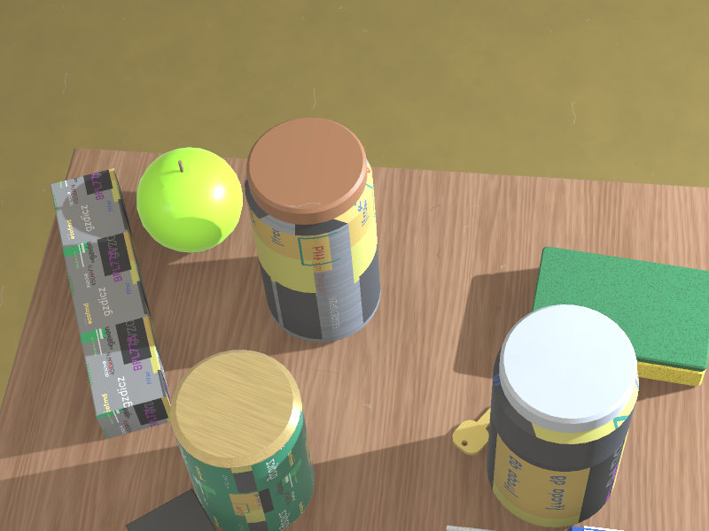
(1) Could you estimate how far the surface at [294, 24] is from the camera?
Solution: I'd say 2117 millimeters.
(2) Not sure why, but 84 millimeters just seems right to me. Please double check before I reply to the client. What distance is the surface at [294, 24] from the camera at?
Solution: Maybe 2117 millimeters.
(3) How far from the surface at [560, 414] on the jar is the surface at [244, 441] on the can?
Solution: Looks like 173 millimeters.
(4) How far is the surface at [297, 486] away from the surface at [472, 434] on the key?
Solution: ~125 millimeters
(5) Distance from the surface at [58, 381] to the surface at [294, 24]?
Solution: That's roughly 1291 millimeters.
